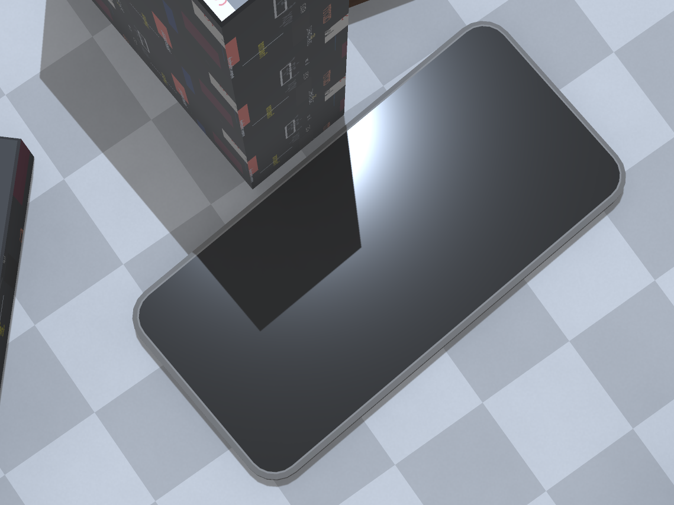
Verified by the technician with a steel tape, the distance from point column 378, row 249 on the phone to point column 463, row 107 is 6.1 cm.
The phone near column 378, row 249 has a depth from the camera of 68.6 cm.
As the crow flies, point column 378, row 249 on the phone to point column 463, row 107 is 6.1 cm.
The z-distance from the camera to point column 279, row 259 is 68.5 cm.
